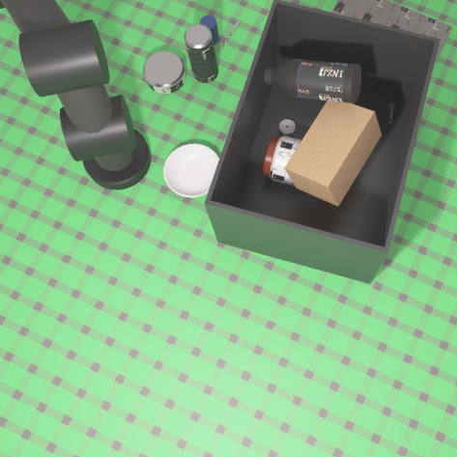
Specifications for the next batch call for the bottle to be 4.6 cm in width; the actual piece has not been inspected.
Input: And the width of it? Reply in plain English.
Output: The bottle has a width of 6.3 cm.
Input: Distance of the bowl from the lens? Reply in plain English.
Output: The distance from the camera to the bowl is 125.1 cm.
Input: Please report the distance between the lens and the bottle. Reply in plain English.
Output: The bottle is at a depth of 106.7 cm.
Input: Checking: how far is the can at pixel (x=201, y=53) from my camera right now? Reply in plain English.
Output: Relative to the camera, the can at pixel (x=201, y=53) sits at a depth of 120.7 cm.
